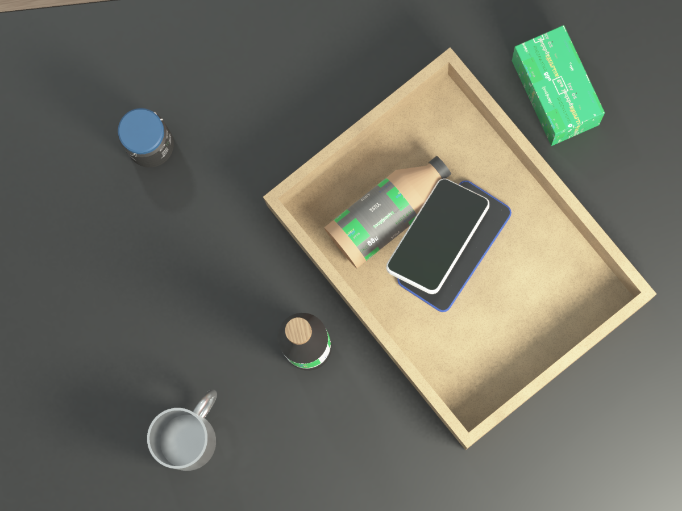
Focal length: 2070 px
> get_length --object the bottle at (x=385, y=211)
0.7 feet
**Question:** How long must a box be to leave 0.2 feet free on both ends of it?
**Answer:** 1.1 feet.

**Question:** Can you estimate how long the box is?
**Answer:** Roughly 0.5 feet.

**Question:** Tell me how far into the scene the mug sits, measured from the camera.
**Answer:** Roughly 10.7 feet.

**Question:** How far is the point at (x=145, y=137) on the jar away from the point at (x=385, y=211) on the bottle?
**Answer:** Roughly 1.3 feet.

